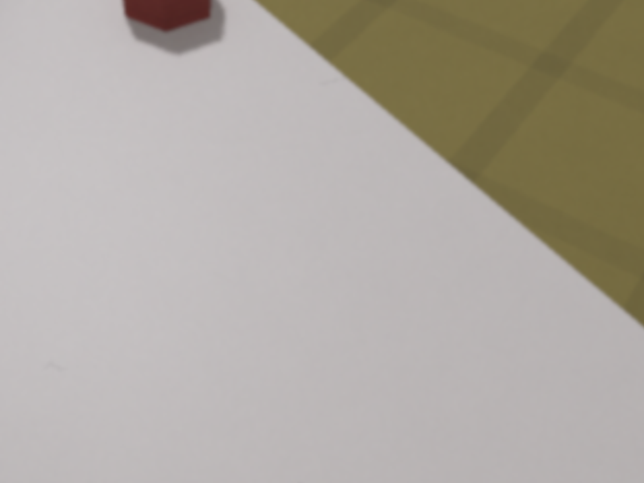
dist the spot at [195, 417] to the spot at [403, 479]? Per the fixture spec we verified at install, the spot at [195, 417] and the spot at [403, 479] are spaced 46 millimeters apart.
46 millimeters
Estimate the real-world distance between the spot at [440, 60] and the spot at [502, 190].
55 millimeters
